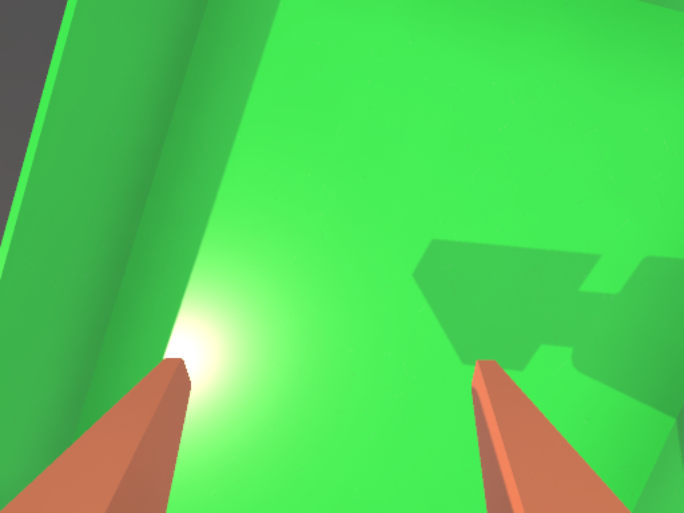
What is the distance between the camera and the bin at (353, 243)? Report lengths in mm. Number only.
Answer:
229
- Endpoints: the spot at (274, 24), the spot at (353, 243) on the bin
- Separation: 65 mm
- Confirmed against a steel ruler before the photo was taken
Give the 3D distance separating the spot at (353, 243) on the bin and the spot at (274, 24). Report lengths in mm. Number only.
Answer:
65
